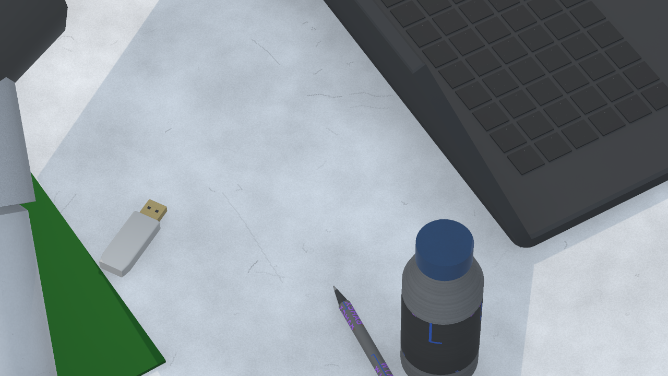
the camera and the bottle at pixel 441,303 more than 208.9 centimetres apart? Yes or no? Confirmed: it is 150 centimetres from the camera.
No
